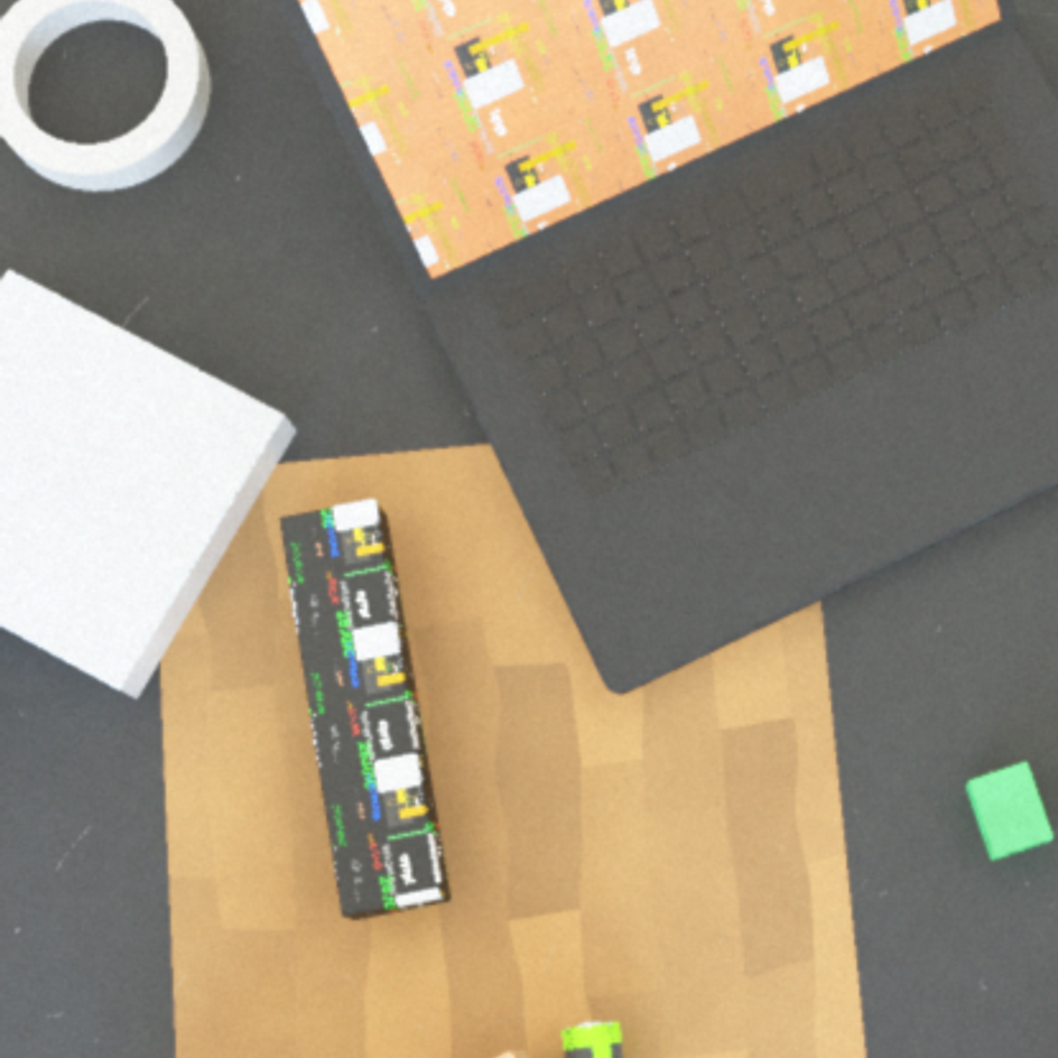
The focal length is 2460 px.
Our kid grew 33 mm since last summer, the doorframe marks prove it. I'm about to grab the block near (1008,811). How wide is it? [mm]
28
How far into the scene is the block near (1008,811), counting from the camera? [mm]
1124
